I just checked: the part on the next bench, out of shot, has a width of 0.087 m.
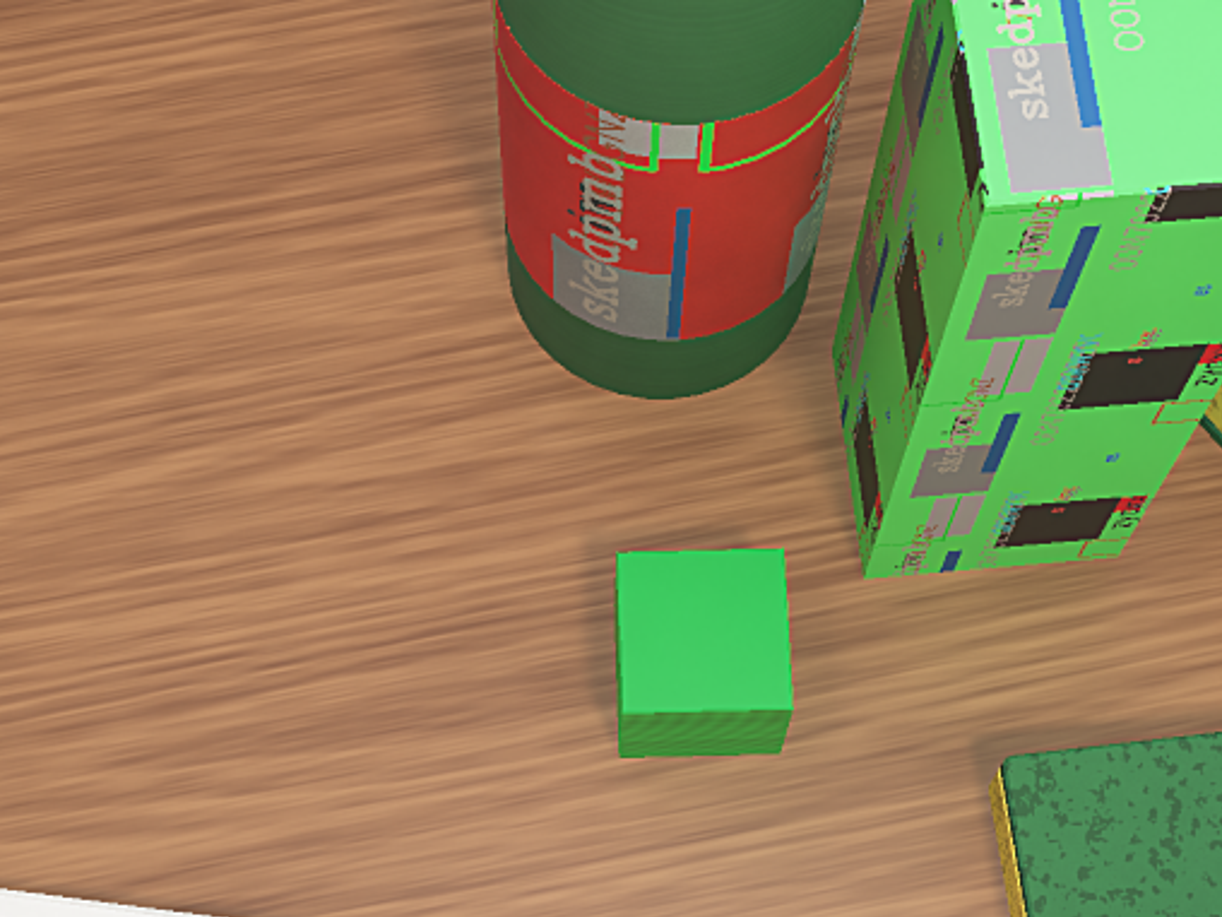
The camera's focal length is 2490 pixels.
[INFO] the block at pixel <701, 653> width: 0.04 m
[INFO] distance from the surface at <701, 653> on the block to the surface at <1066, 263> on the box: 0.17 m
